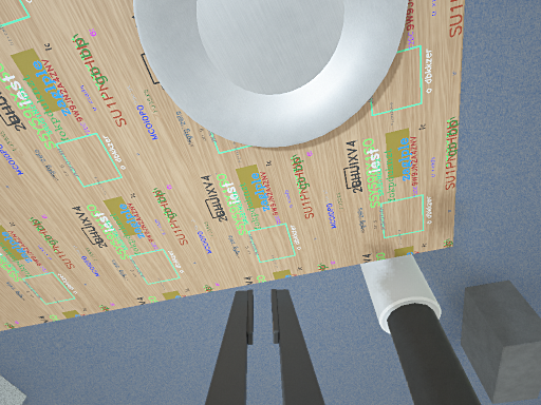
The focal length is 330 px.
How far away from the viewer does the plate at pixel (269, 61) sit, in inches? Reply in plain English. The range from the camera to the plate at pixel (269, 61) is 12.3 inches.
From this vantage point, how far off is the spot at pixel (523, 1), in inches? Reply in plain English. The distance between the lens and the spot at pixel (523, 1) is 41.2 inches.
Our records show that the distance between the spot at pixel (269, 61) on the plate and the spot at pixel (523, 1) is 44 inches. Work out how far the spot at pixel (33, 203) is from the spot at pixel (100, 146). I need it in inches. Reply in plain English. The straight-line distance between the spot at pixel (33, 203) and the spot at pixel (100, 146) is 4.7 inches.
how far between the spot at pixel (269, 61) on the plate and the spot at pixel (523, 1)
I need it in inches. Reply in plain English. A string stretched from the spot at pixel (269, 61) on the plate to the spot at pixel (523, 1) would measure 44 inches.
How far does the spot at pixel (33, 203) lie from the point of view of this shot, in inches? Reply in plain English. The z-distance from the camera to the spot at pixel (33, 203) is 14.8 inches.
